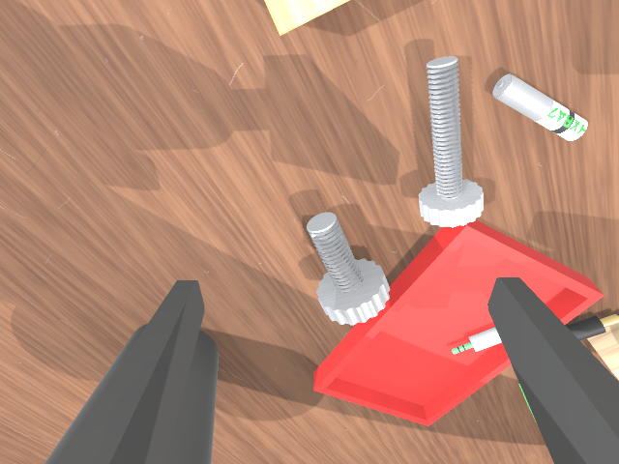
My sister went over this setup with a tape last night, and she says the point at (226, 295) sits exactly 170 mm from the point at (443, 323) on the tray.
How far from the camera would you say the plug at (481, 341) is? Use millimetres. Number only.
296
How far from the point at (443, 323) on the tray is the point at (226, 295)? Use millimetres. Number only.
170
